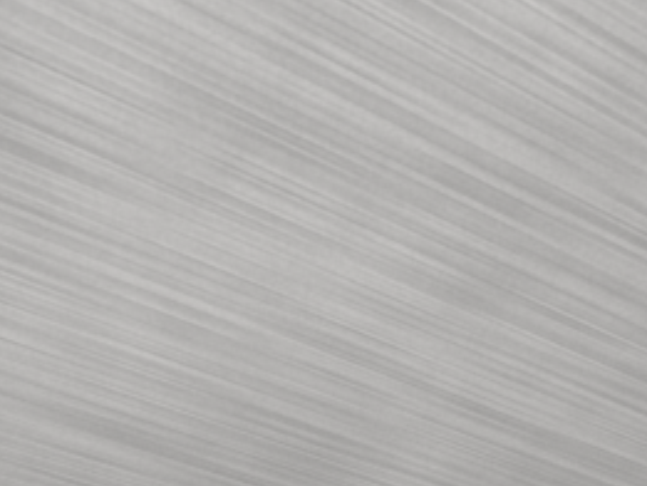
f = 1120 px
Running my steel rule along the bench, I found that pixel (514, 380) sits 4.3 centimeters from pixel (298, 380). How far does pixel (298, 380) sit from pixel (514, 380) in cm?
4.3 centimeters.
